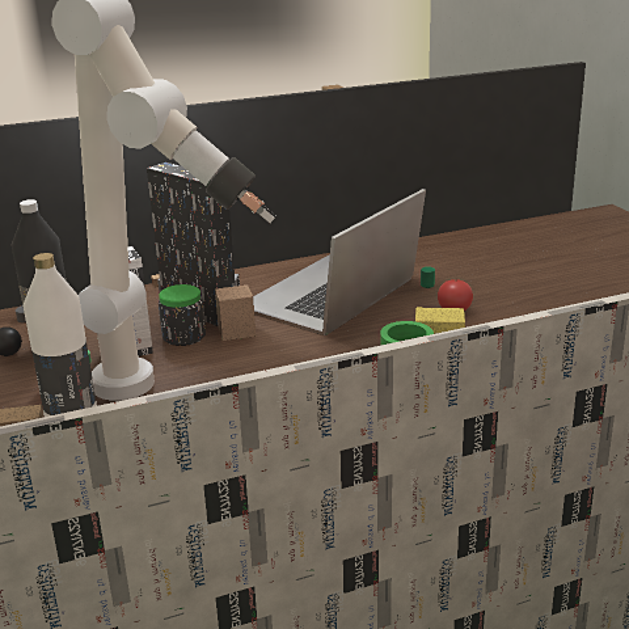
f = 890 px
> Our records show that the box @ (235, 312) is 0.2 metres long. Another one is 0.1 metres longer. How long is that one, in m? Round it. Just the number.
0.3
